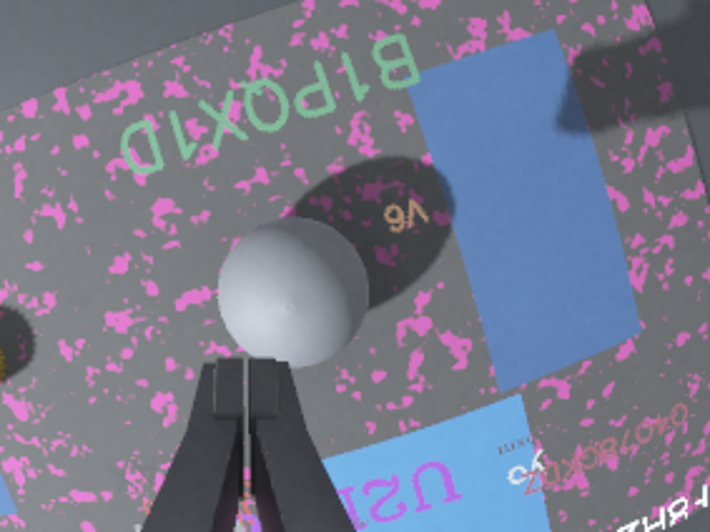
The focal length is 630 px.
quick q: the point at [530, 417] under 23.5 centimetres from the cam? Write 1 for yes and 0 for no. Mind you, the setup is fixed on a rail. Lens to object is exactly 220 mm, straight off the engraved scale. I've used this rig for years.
1
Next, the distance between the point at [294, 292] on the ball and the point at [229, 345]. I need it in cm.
about 5.6 centimetres
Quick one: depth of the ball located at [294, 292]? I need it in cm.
about 16.3 centimetres
